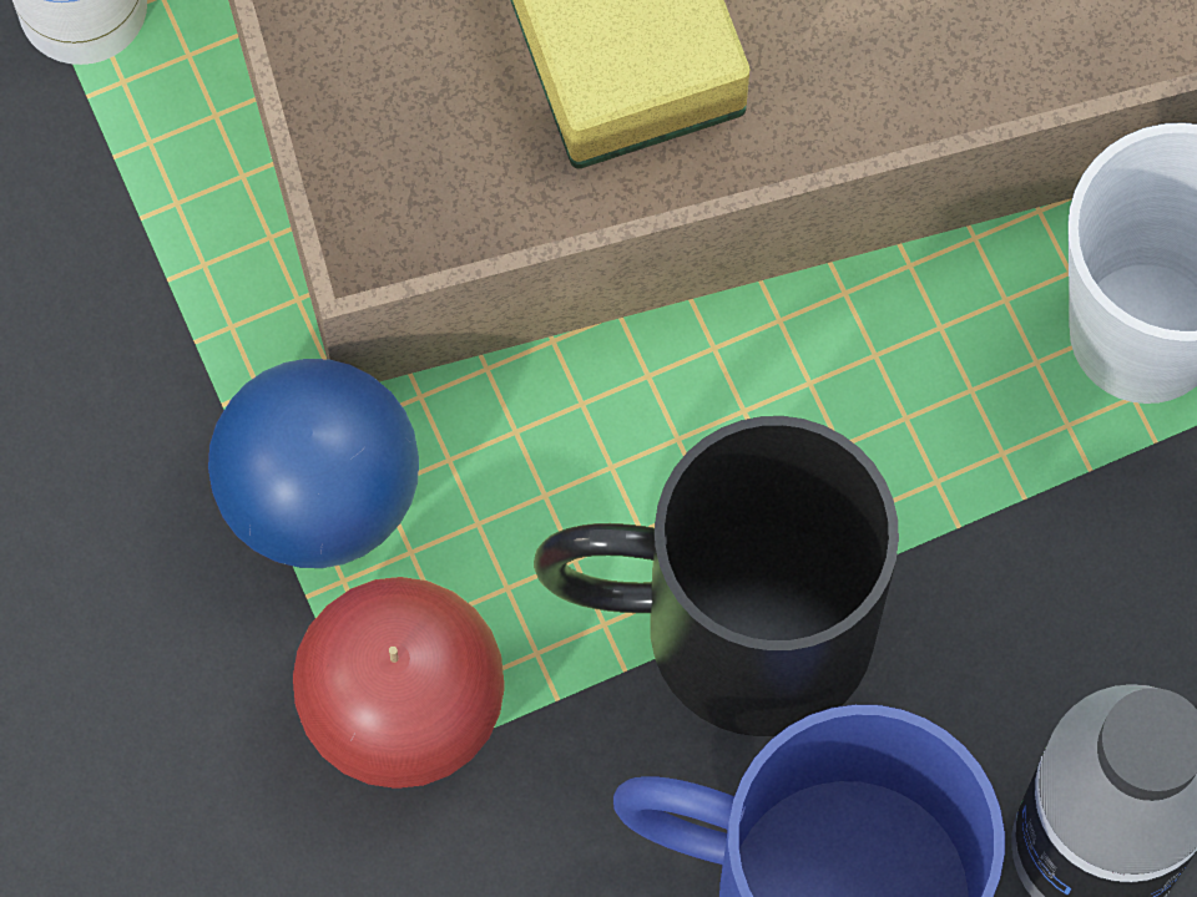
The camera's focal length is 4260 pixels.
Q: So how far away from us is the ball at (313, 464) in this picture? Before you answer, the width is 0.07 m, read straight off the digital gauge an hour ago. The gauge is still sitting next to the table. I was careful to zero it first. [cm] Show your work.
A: Actual size ≈ 7.0 cm (given)
Endpoints: (208, 463), (418, 463)
Apparent size = 418 − 208 = 210 px
Depth = focal length × actual size ÷ apparent size = 4260 × 7.0 ÷ 210 = 142.0 cm
